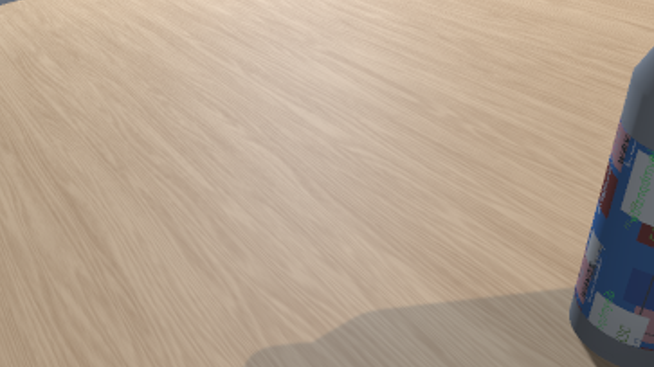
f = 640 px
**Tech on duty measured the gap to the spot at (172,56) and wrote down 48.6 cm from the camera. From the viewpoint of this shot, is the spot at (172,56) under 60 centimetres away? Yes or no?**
yes

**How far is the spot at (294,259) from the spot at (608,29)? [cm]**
30.7 centimetres

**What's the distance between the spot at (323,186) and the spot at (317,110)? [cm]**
It comes to 8.2 centimetres.

